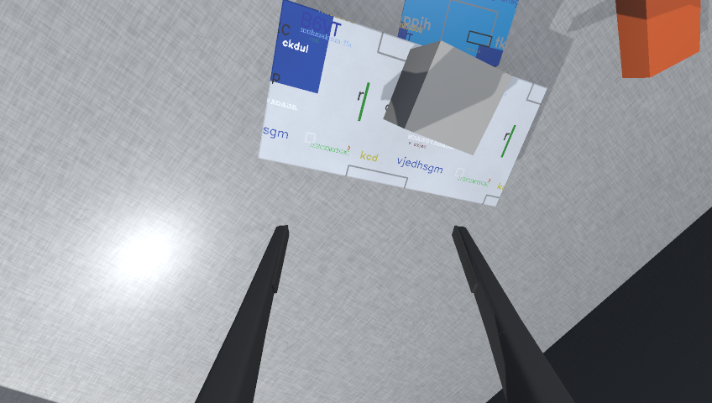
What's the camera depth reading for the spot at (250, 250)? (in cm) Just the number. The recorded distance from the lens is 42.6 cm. 42.6
